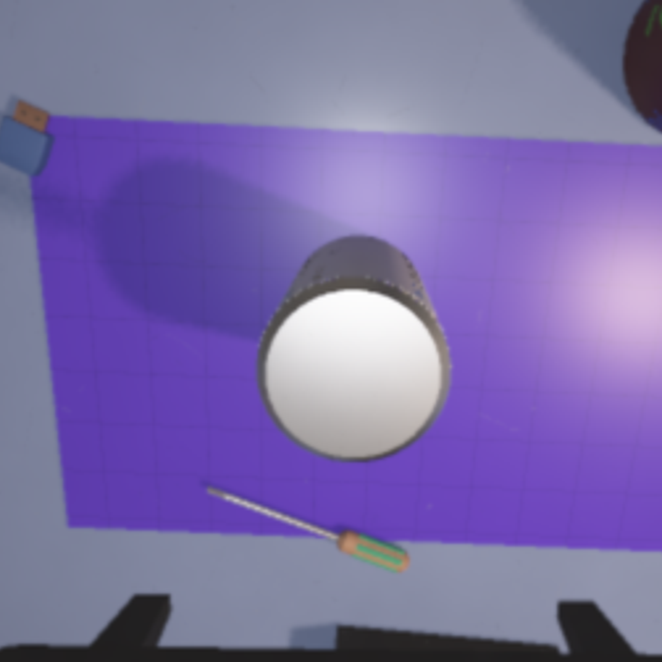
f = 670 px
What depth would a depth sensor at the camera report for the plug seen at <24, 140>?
32.1 cm
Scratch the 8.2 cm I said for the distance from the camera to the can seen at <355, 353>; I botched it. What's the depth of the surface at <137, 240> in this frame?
34 cm
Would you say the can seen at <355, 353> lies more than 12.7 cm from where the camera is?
Yes
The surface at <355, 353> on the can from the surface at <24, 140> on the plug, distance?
20 cm
